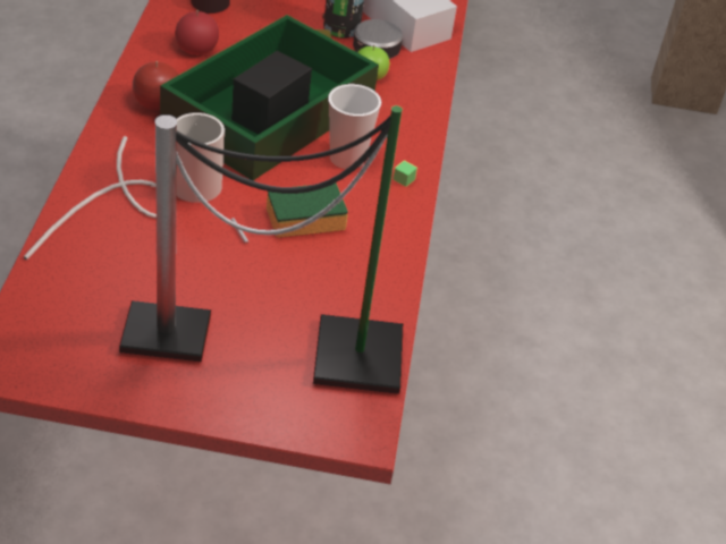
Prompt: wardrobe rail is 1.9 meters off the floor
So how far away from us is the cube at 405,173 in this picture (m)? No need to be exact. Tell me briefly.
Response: 2 meters or so.

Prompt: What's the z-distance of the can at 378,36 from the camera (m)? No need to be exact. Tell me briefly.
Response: Roughly 2.2 meters from the viewpoint.

